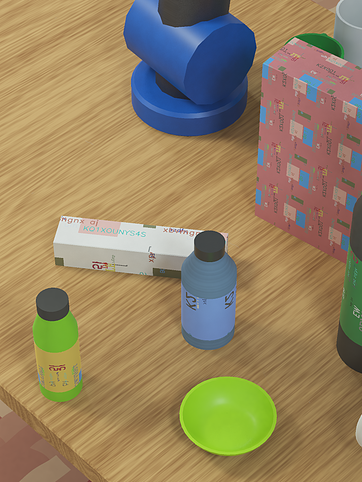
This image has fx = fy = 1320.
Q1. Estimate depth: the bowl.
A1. 1.27 m

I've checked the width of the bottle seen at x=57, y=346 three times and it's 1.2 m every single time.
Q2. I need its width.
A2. About 0.04 m, going by the photo. Is 1.2 m a typo?

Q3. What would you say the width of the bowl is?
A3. 0.09 m

